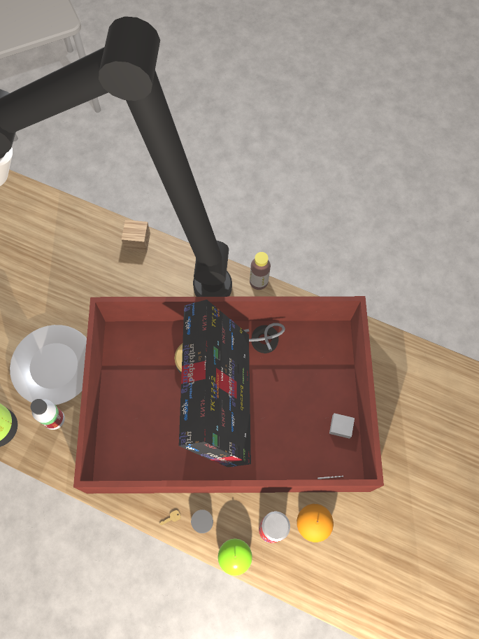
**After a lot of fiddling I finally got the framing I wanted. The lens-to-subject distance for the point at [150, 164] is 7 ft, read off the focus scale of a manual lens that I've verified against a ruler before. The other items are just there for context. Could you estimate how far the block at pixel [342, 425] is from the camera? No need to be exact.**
4 ft

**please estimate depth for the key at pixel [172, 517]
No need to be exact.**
3 ft

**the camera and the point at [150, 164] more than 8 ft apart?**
nope

